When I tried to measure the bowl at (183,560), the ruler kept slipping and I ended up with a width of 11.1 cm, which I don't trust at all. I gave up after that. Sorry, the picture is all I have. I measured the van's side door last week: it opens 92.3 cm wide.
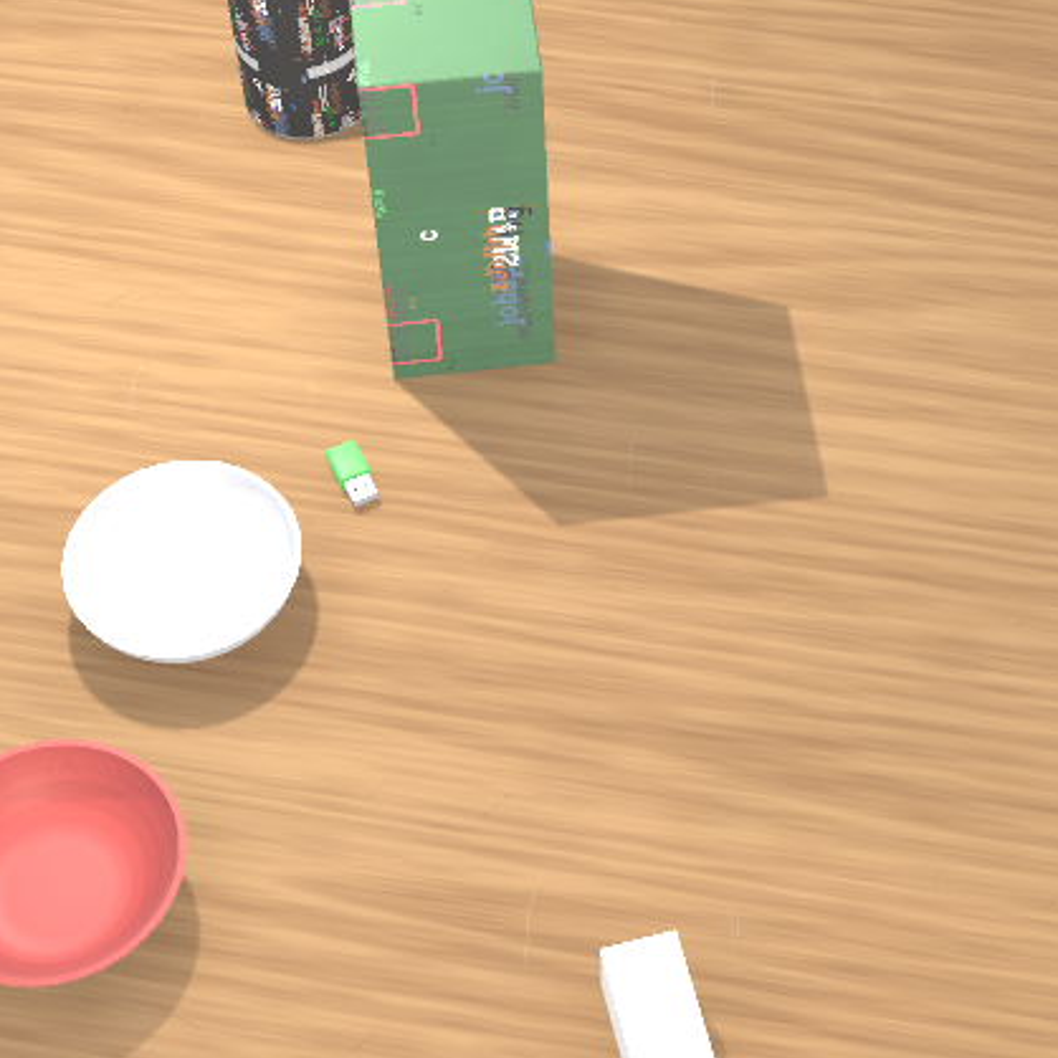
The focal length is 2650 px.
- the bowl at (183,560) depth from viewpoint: 118 cm
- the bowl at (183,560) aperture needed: 10.2 cm
